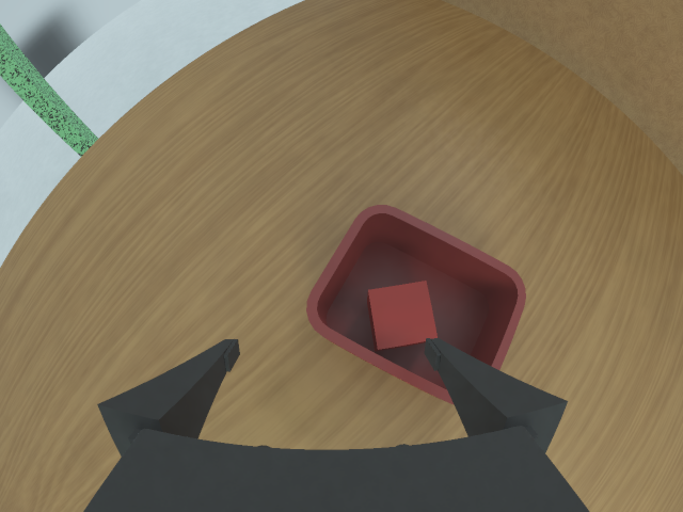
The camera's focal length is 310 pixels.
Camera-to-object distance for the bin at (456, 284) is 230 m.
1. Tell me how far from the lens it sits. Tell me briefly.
I think there's been a mix-up: it looks like 230 millimetres, not 230 m.
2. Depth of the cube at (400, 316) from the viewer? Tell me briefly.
That's 187 millimetres.
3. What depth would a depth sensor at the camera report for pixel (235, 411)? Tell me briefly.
That's 210 millimetres.
